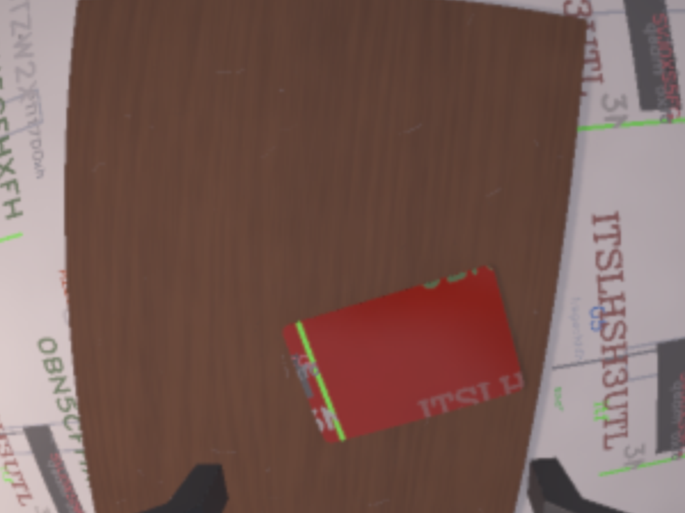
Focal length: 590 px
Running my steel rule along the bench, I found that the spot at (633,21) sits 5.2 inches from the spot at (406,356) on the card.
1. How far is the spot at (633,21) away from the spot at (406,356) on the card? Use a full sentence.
As the crow flies, the spot at (406,356) on the card to the spot at (633,21) is 5.2 inches.
